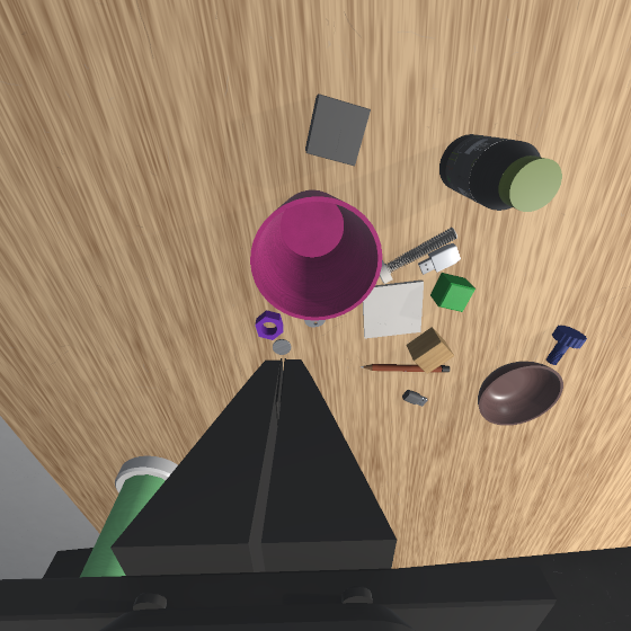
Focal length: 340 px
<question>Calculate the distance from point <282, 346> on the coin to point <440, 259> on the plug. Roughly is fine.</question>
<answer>18 centimetres</answer>
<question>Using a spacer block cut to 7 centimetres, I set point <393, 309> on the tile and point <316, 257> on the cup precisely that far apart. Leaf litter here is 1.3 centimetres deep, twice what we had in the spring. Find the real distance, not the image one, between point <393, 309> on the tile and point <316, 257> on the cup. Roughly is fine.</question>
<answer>7 centimetres</answer>
